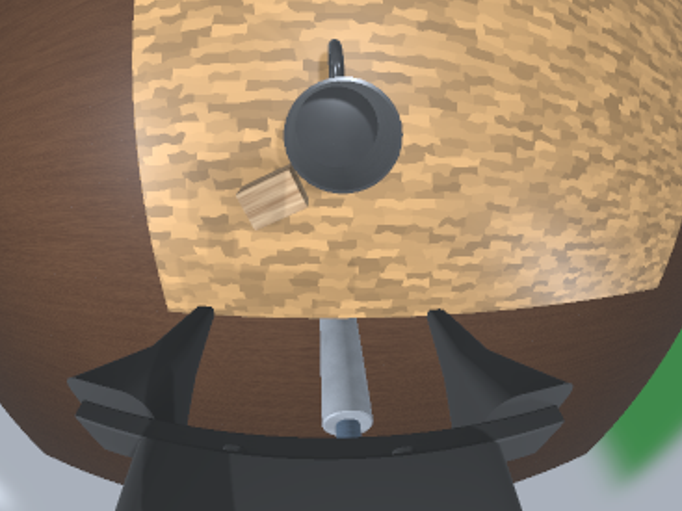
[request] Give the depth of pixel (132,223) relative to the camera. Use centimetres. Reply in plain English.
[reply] It's 129.2cm away.
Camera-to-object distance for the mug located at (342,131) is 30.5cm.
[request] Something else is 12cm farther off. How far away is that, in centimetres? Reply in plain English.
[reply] Going by the figure you gave, it's 42.5cm.
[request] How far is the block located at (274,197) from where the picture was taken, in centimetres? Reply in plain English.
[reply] Depth: 30.2cm.
